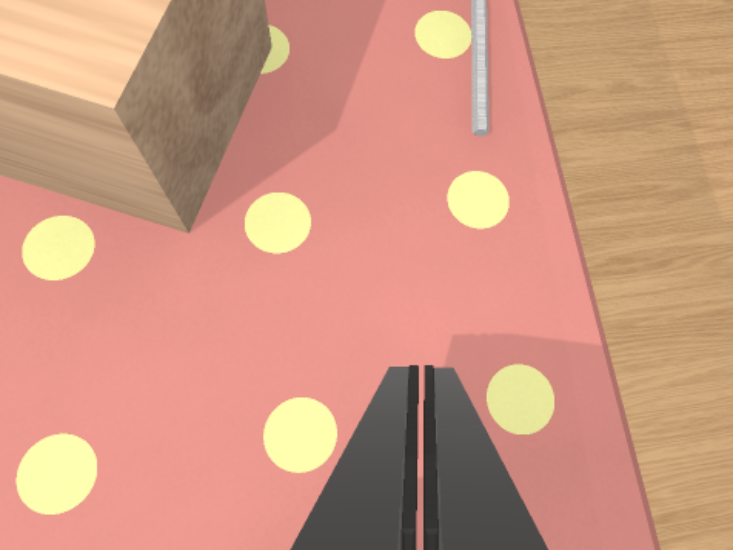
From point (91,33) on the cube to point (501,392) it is 0.092 meters.
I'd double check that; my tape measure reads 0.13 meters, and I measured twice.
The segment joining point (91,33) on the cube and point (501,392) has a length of 0.13 meters.
